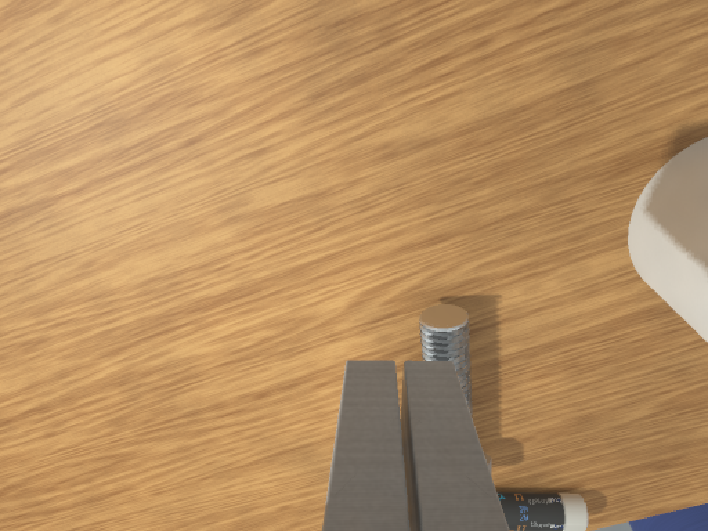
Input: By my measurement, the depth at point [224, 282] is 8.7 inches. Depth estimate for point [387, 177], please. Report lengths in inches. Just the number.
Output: 7.9
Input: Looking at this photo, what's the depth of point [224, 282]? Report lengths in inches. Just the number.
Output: 8.7
